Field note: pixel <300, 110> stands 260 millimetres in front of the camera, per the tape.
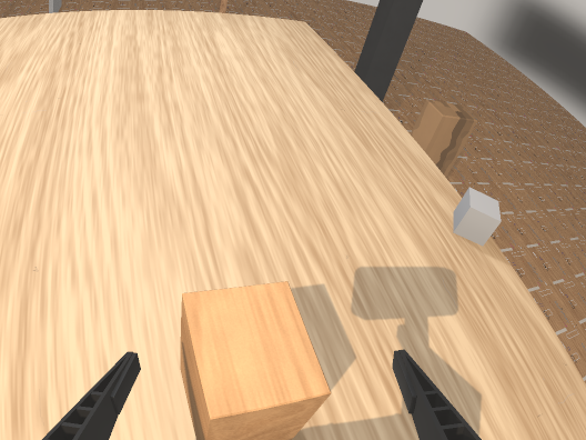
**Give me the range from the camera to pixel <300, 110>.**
260 millimetres

